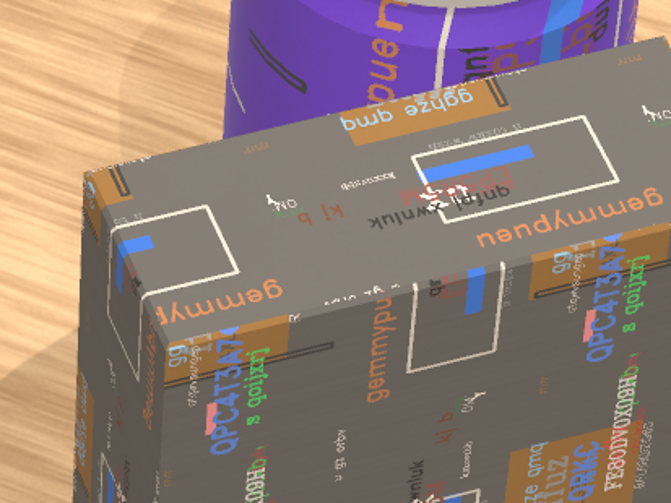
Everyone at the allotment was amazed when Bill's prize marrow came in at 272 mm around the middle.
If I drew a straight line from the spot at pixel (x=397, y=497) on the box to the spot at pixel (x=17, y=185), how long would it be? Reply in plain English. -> Taking depth into account, the spot at pixel (x=397, y=497) on the box and the spot at pixel (x=17, y=185) are 223 mm apart.
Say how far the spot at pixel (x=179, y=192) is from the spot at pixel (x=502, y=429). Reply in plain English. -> From the spot at pixel (x=179, y=192) to the spot at pixel (x=502, y=429) it is 65 mm.
